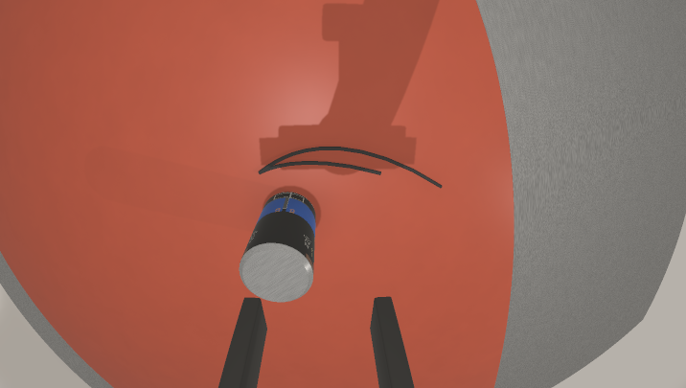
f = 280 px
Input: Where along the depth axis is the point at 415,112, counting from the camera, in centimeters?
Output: 30.3 cm.
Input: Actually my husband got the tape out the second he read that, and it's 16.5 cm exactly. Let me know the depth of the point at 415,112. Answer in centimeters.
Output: 16.5 cm.
